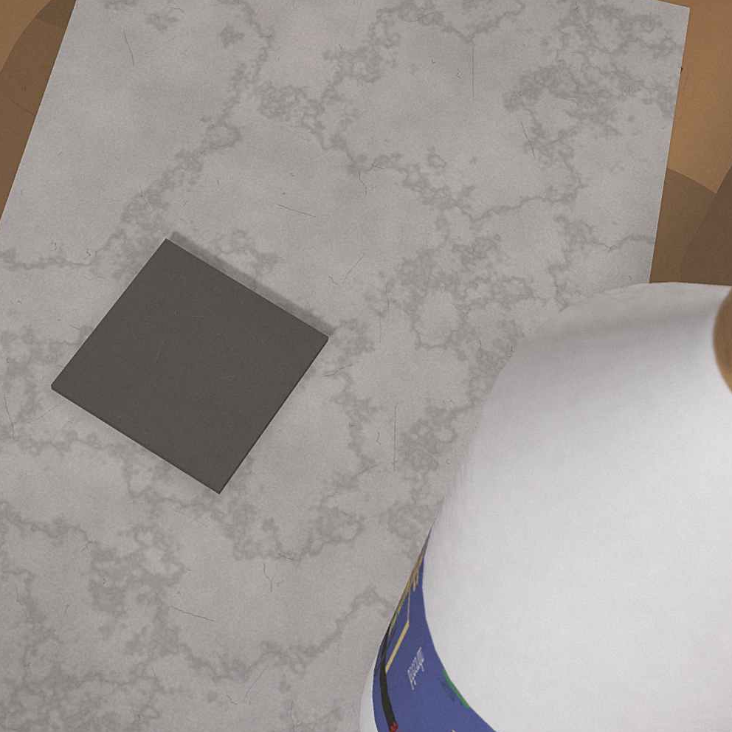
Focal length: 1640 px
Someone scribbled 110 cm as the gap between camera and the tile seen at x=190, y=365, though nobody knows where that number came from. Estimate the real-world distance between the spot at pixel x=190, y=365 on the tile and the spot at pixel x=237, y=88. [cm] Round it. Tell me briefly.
It comes to 12 cm.

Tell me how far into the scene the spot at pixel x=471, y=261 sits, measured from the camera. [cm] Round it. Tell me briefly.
61 cm from the camera.

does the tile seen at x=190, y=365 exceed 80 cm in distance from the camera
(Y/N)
N

